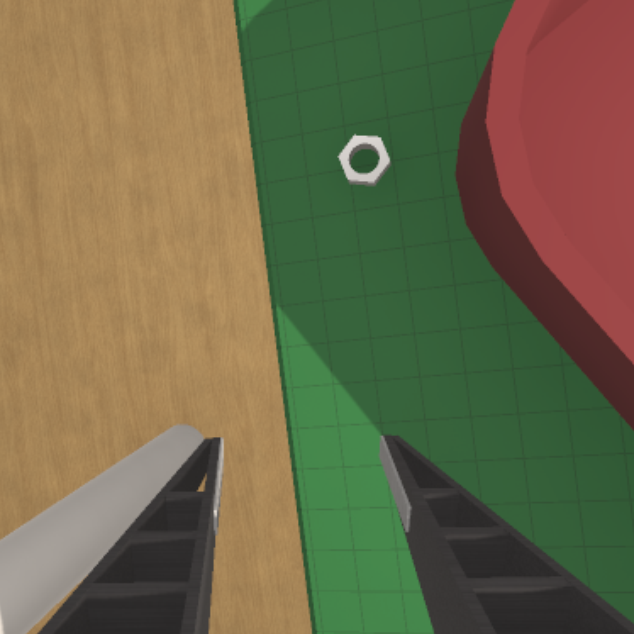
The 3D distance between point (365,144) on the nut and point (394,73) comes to 0.023 metres.
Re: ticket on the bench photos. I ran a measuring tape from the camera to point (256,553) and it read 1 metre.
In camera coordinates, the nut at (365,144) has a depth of 0.16 metres.
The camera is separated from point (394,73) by 0.163 metres.
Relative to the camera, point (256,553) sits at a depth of 1 metre.
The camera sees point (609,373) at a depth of 0.133 metres.
